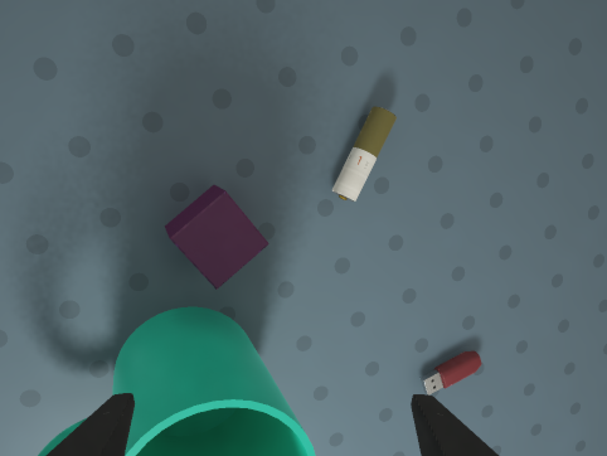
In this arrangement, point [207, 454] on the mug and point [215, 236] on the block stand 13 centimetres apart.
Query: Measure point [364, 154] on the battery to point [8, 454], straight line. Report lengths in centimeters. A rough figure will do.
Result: 26 centimetres
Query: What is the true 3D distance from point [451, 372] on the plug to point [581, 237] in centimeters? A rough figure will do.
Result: 14 centimetres
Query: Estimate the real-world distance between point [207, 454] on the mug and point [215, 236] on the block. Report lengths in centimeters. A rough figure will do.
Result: 13 centimetres
